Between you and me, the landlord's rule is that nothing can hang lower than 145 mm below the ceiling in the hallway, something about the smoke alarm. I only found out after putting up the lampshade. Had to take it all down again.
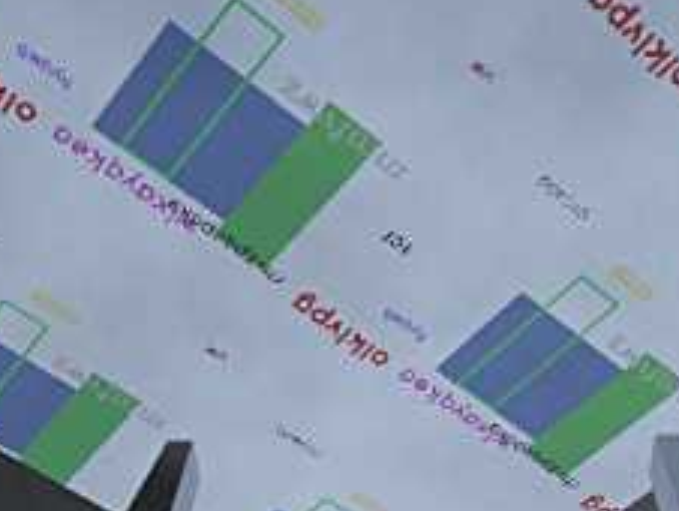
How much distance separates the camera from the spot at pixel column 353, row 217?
222 mm.
